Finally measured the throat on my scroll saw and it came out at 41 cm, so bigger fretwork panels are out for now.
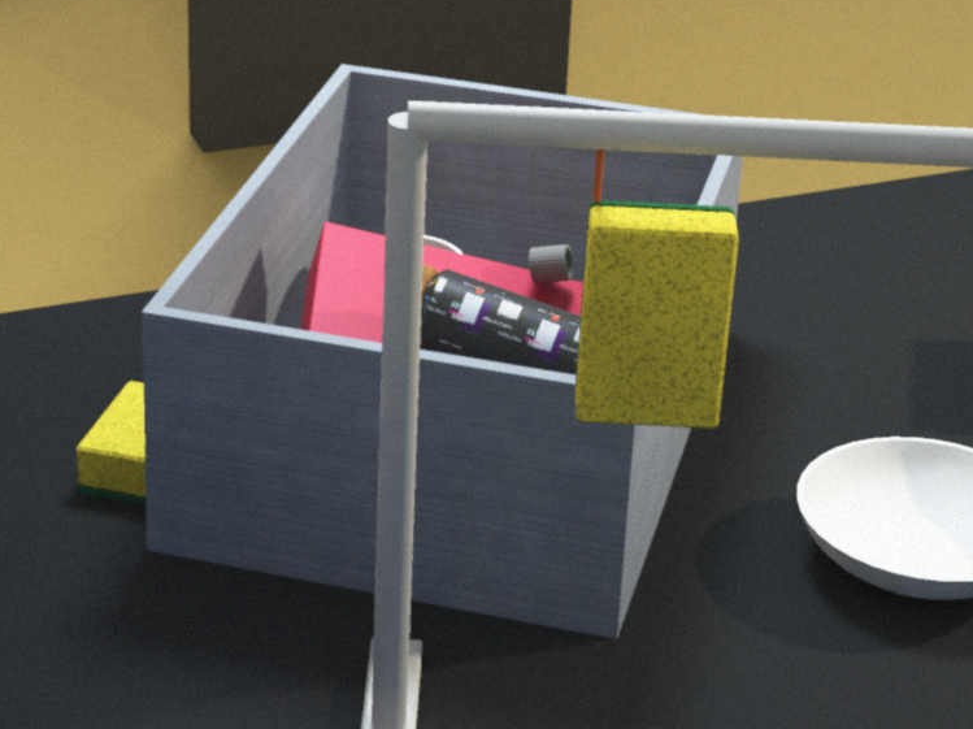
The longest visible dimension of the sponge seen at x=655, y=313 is 11 cm.
